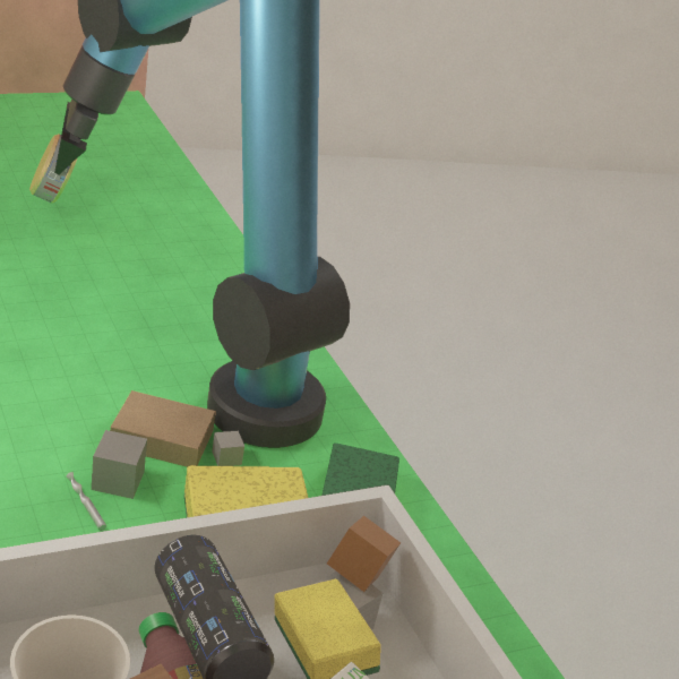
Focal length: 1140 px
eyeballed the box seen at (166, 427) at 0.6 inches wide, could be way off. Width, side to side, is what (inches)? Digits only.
3.8
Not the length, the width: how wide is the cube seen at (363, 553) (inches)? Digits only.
1.6
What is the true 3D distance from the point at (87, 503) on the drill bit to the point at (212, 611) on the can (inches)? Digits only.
10.5
